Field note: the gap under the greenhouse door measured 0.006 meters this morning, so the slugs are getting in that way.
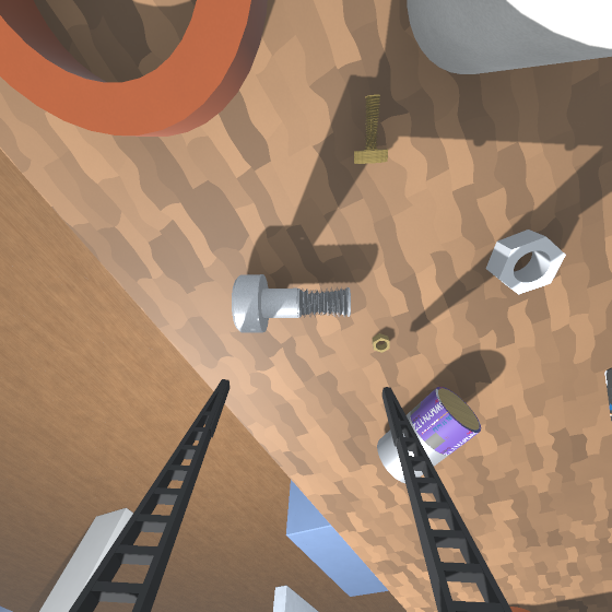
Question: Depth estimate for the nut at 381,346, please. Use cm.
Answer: Its depth is about 18.2 cm.

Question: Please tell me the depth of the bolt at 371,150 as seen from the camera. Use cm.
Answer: That's 12.5 cm.

